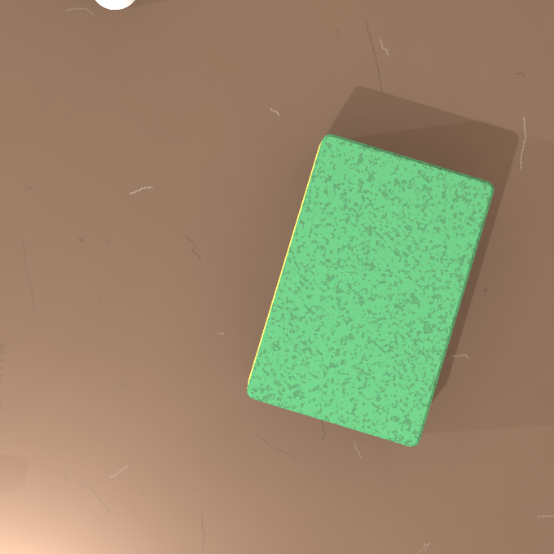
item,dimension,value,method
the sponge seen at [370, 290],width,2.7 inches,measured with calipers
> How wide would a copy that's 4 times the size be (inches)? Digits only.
10.8
